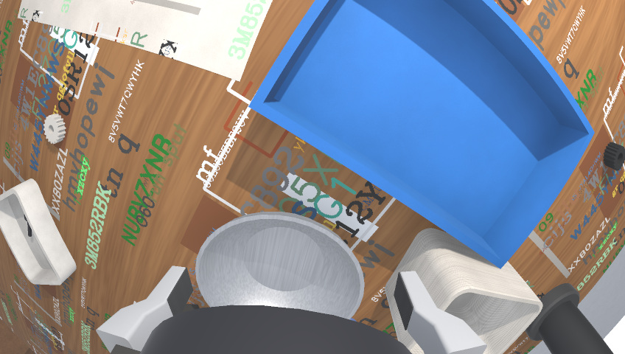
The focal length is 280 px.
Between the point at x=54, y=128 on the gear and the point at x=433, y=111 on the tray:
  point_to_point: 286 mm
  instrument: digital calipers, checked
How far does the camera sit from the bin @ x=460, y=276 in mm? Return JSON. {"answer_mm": 138}
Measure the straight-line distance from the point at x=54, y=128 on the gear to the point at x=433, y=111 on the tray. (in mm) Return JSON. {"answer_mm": 286}
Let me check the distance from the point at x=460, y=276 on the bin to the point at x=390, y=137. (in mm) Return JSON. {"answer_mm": 92}
